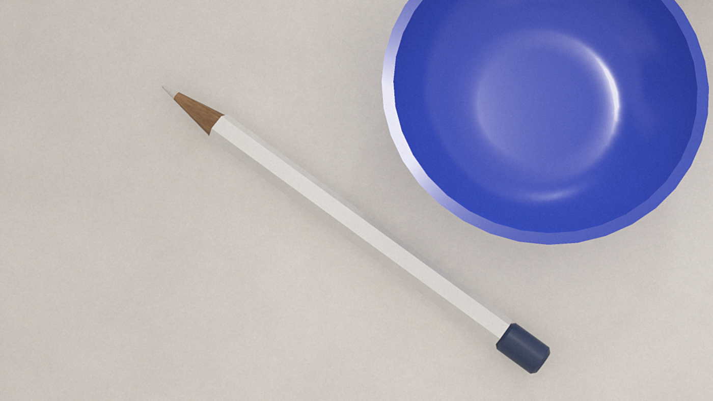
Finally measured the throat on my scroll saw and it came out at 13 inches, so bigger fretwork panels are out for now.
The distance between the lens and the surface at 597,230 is 11.2 inches.
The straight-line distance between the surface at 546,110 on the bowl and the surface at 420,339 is 2.8 inches.
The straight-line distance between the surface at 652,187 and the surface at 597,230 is 0.8 inches.
